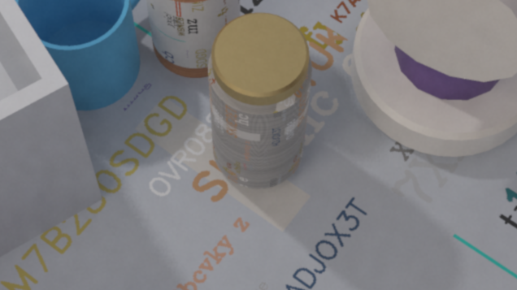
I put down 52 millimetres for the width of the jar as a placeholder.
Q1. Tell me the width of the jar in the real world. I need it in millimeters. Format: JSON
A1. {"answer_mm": 62}

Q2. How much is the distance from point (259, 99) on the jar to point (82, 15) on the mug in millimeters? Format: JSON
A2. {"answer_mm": 229}

